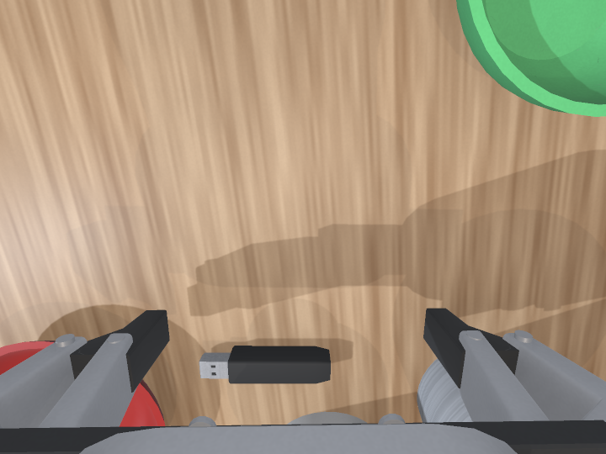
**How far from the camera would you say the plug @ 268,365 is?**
Looks like 12.1 centimeters.

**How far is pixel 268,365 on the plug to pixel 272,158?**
I get 8 centimeters.

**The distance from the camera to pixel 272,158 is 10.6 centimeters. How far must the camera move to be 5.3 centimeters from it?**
Going by the figure you gave, it's 5.3 centimeters.

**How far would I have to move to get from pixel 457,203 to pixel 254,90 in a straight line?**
8.1 centimeters

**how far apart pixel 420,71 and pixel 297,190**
It comes to 5.6 centimeters.

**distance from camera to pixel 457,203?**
The camera is 11 centimeters from pixel 457,203.

